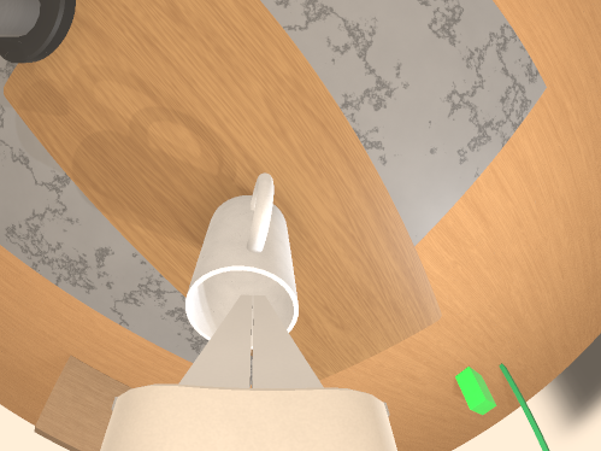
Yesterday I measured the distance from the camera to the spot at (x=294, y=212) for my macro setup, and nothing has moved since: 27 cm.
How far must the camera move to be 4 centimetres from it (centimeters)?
23
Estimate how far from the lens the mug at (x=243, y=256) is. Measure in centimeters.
17.3
